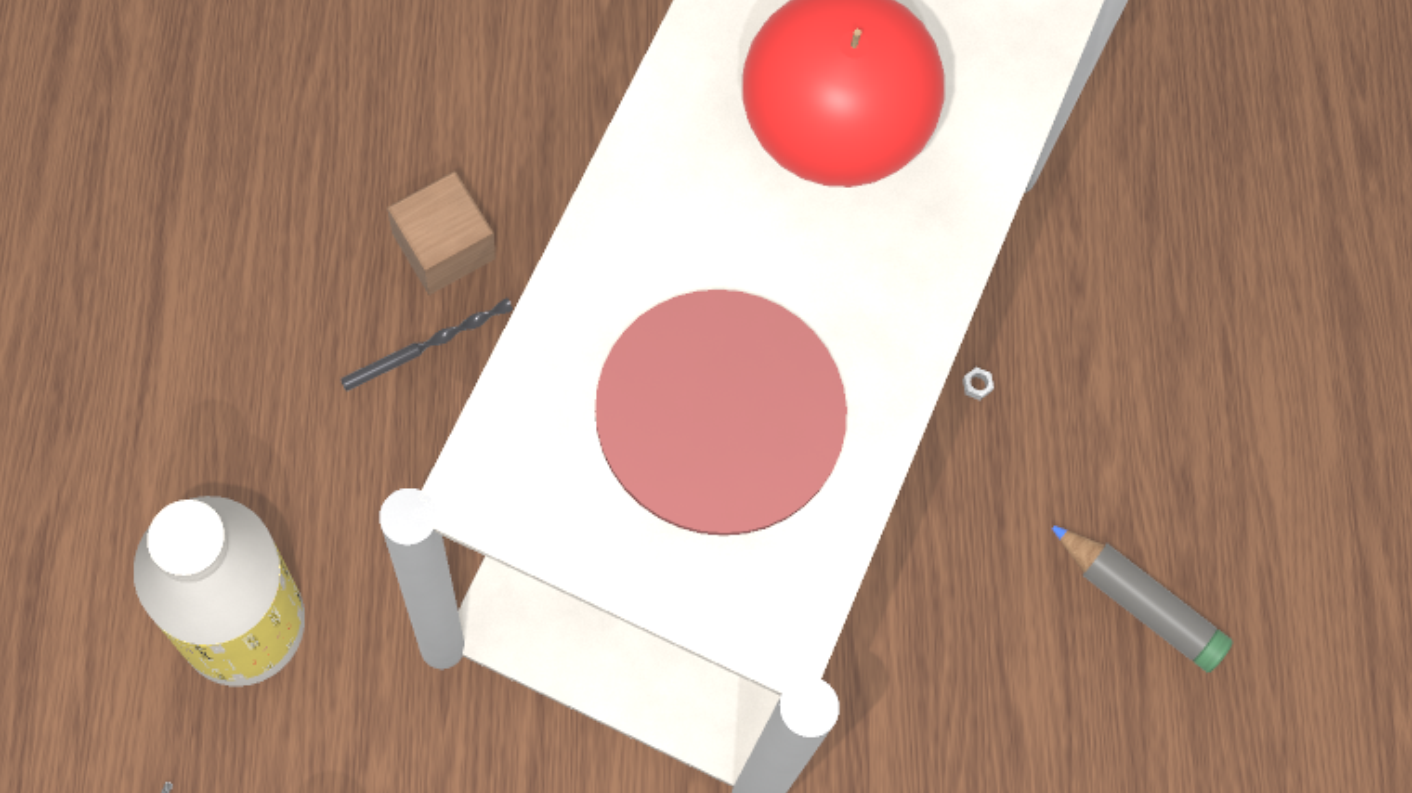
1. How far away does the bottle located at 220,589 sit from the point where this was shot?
87.2 centimetres
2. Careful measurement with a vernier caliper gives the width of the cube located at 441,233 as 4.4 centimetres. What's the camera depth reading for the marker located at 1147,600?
104.3 centimetres
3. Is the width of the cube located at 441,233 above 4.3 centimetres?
yes
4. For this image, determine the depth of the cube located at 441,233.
109.6 centimetres
